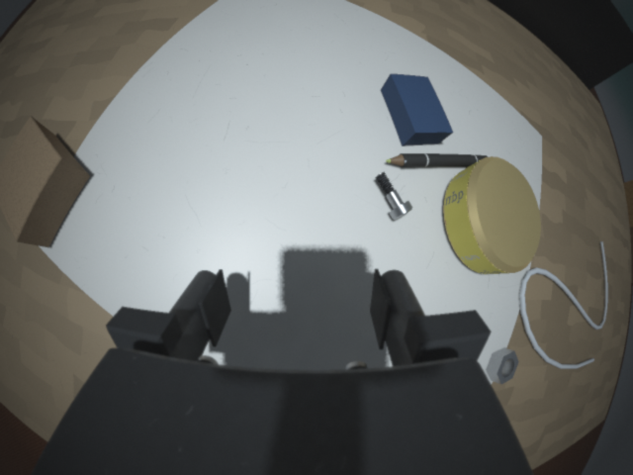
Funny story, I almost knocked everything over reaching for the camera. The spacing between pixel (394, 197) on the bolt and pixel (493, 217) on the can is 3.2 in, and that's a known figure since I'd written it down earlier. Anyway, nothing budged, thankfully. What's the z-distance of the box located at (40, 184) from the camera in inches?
4.6 in
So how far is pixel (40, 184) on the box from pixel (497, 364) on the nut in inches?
16.4 in
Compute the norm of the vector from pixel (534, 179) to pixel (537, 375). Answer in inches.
9.6 in
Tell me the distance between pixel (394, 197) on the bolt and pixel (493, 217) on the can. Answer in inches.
3.2 in
